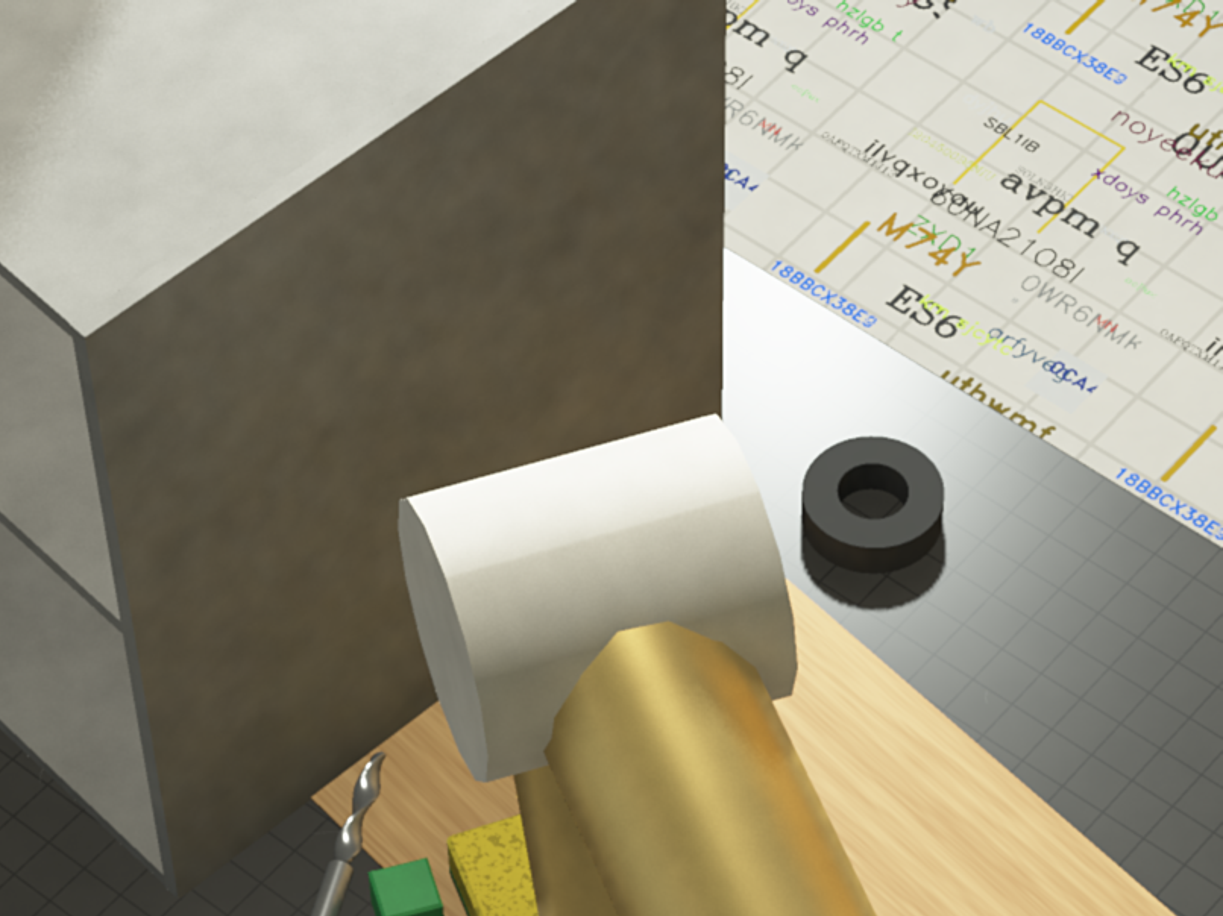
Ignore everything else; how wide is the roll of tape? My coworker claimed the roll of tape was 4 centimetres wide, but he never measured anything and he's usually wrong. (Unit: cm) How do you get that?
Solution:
Depth: about 198.4 cm
Endpoints: (801, 504), (943, 504)
Size in the image = 943 - 801 = 142 px
Focal length: about 4480 px
Actual size = depth * size in the image / focal length = 198.4 * 142 / 4480 = 6.3 cm
